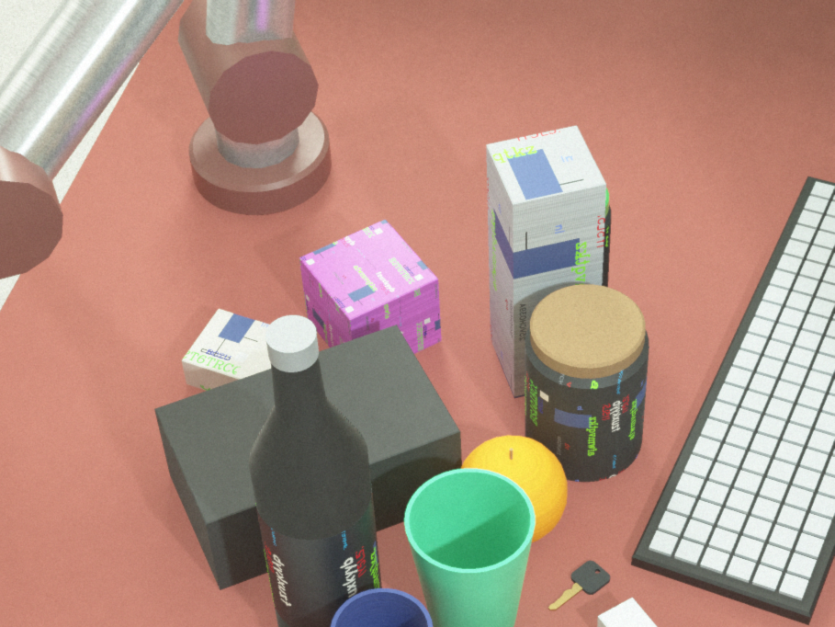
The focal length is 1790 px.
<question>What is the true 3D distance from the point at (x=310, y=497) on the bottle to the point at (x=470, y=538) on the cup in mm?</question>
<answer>around 188 mm</answer>
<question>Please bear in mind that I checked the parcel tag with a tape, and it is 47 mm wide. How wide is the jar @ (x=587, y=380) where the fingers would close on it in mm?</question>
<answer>around 86 mm</answer>
